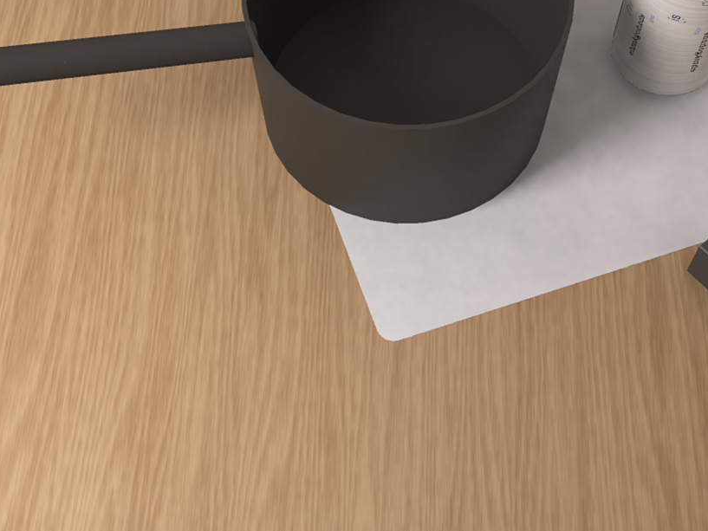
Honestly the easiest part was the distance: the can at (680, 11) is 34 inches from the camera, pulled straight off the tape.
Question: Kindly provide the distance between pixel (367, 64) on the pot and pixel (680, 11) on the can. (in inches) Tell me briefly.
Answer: 10 inches

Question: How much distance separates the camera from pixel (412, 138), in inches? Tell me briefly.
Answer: 31.4 inches from the camera.

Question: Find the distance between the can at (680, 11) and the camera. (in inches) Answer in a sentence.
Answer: It's 34 inches, as stated.

